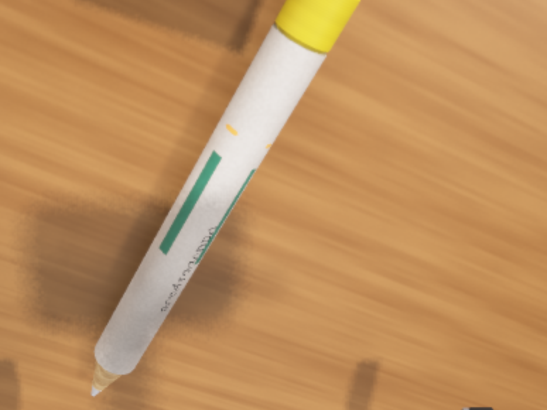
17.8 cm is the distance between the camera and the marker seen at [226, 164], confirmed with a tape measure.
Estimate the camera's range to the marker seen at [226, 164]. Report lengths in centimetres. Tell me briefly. The depth of the marker seen at [226, 164] is 17.8 cm.
